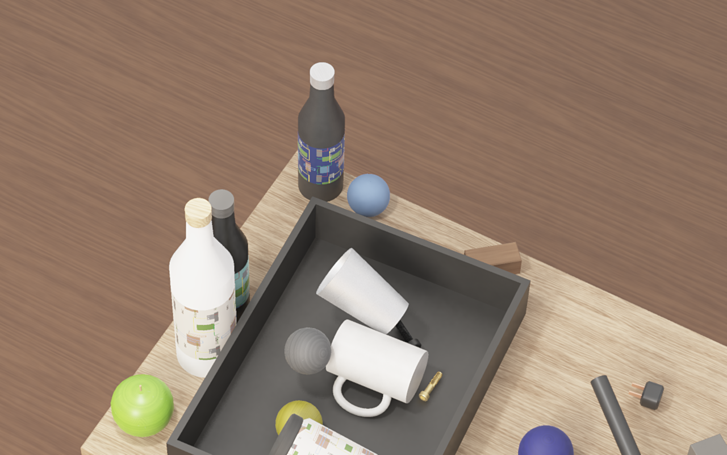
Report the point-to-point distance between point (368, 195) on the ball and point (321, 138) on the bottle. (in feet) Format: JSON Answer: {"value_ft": 0.4}
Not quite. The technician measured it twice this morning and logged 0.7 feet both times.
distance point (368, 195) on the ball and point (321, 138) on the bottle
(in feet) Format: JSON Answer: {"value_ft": 0.7}
